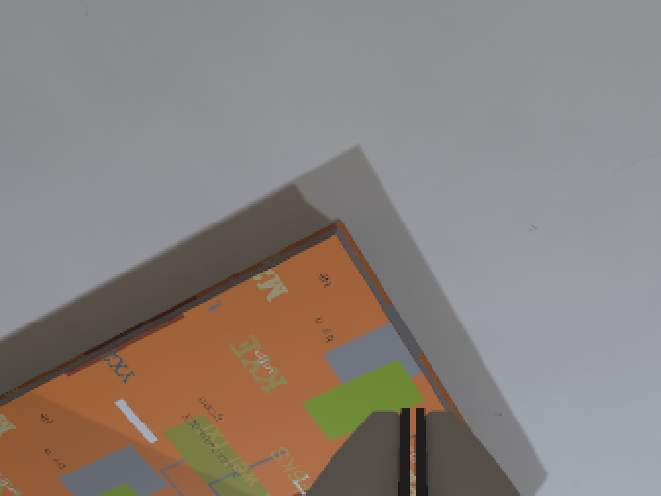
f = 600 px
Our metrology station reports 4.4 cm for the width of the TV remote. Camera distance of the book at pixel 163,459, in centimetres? 25.5
